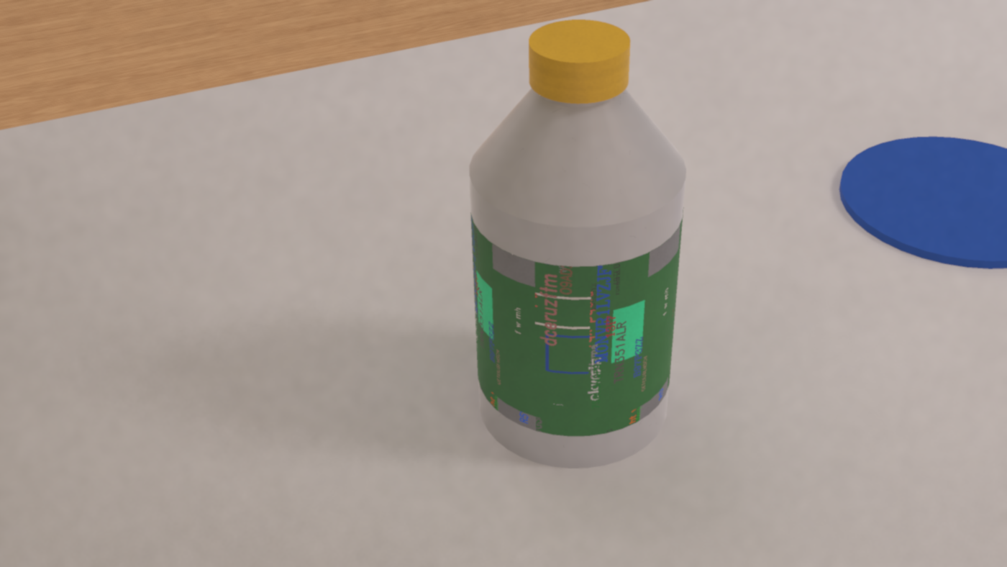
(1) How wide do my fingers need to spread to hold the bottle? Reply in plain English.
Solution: The width across the bottle works out to 0.065 m.
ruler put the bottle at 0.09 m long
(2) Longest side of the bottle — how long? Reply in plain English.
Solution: The true length of the bottle, not its pixel size, is 0.09 m.
